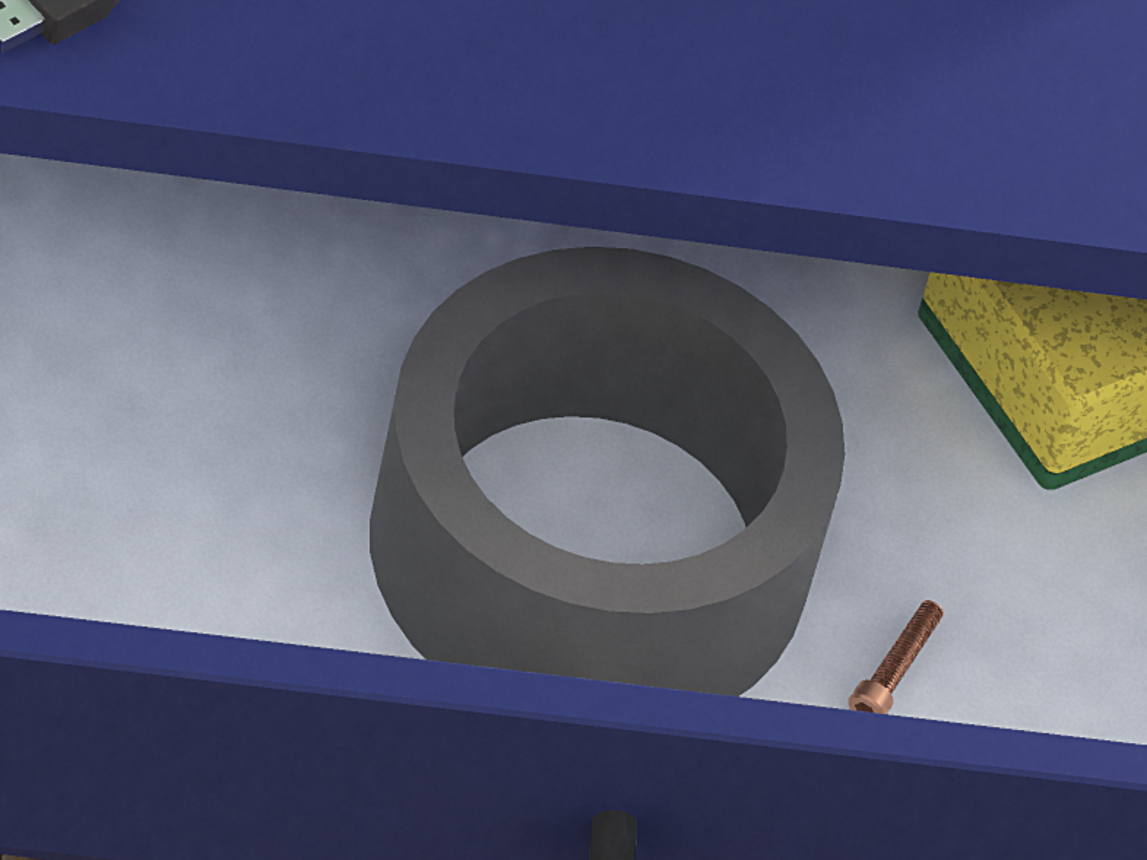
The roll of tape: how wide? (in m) The roll of tape: about 0.1 m.
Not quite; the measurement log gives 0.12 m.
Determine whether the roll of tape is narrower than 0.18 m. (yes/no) Yes.
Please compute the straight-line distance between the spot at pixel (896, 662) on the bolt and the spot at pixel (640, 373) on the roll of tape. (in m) Straight line: 0.11 m.
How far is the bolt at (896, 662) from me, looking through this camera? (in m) The depth is 1.79 m.
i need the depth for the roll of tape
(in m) Depth: 1.82 m.
